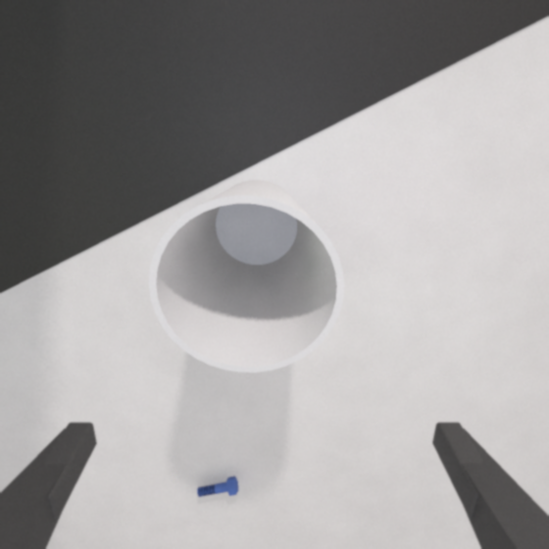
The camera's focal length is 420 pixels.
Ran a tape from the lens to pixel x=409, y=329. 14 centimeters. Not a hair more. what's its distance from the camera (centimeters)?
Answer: 14 centimeters
